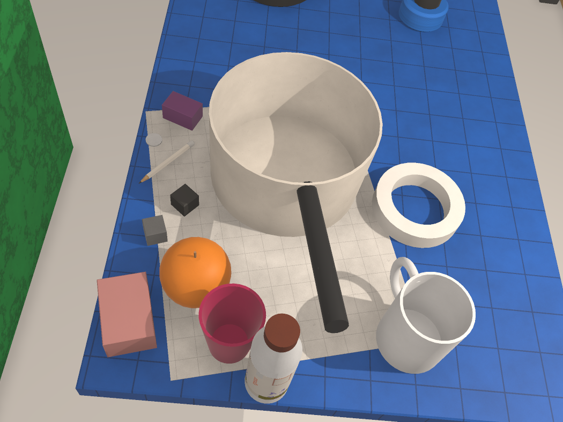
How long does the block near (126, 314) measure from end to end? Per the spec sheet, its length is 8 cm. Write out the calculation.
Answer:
Physical span = 8.0 cm (as stated)
So the length is 8.0 cm.
